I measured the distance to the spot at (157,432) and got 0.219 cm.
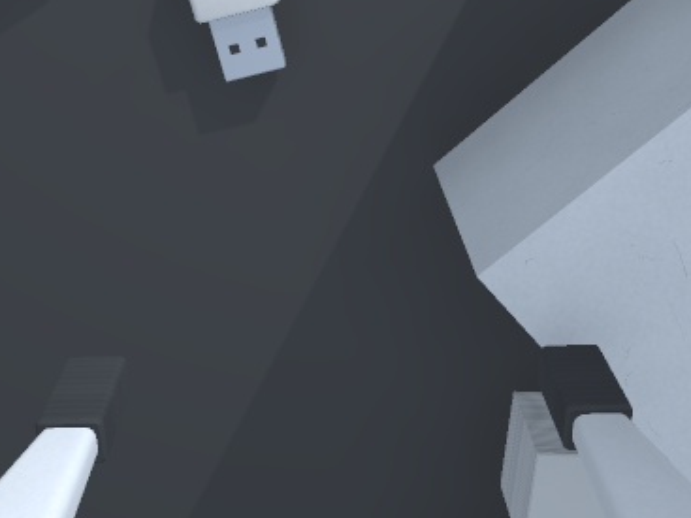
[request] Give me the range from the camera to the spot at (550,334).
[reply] About 0.147 m.
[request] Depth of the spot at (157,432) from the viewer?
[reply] Roughly 0.219 m. The 0.219 cm figure must have the wrong number or unit.
